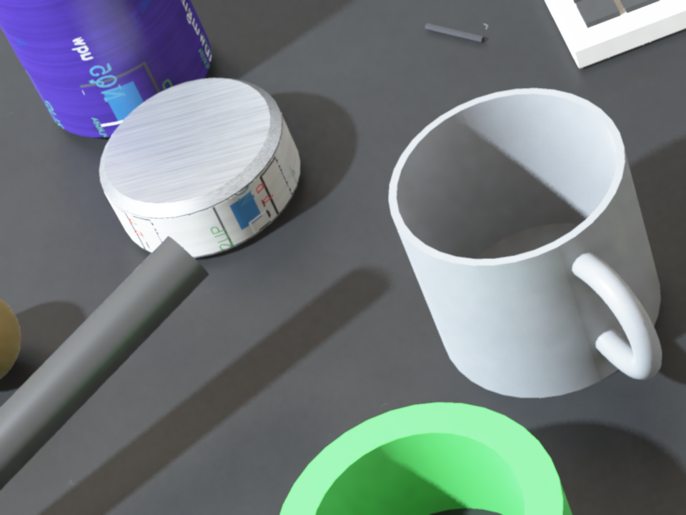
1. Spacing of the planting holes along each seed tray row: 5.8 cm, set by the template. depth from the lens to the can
About 80.1 cm
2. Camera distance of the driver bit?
About 86.9 cm
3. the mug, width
About 8.7 cm
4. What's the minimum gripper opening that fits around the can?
About 8.3 cm
